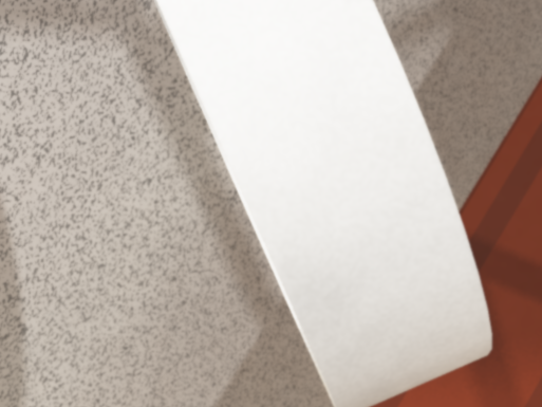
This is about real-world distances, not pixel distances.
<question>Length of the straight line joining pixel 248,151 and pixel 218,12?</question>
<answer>approximately 1.8cm</answer>
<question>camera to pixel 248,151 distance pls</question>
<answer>approximately 18.5cm</answer>
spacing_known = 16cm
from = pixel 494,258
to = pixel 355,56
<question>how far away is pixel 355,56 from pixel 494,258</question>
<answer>16cm</answer>
